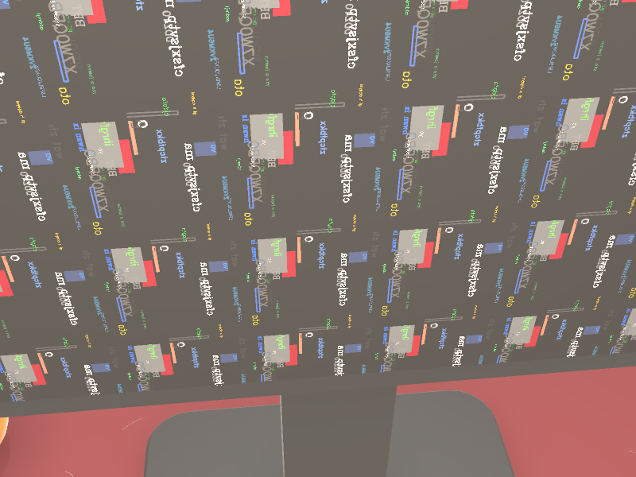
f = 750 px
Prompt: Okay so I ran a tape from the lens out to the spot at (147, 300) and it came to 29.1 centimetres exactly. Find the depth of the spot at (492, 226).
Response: 28.4 centimetres

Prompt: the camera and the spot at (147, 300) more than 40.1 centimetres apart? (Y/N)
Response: N

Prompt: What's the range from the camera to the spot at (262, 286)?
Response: 29.2 centimetres

